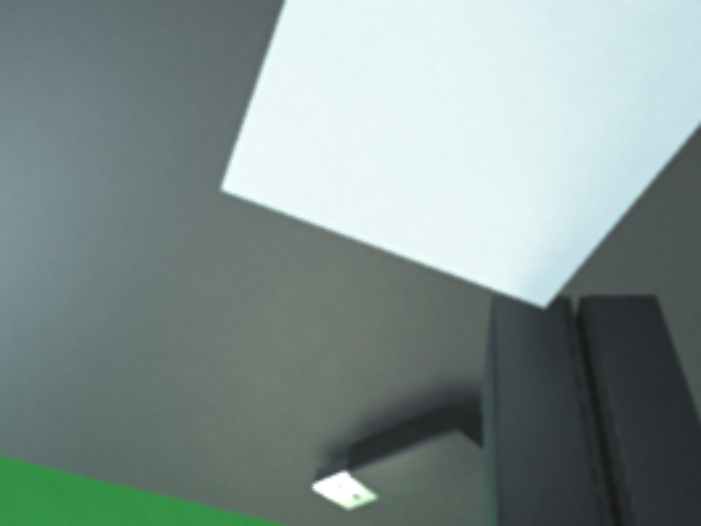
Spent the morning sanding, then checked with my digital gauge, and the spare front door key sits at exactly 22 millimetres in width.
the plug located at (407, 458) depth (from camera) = 172 millimetres.
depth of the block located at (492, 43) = 70 millimetres.
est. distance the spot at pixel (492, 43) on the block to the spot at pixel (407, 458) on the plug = 118 millimetres.
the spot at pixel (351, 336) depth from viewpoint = 160 millimetres.
